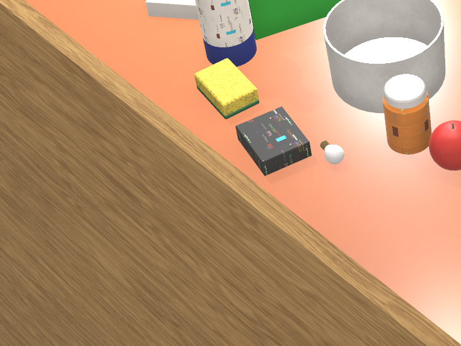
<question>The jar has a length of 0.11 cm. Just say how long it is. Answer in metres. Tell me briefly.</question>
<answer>About 0.11 m, going by the photo. Is 0.11 cm a typo?</answer>
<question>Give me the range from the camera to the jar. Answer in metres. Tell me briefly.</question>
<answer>That's 2.18 m.</answer>
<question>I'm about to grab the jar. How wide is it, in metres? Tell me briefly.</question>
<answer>0.06 m</answer>
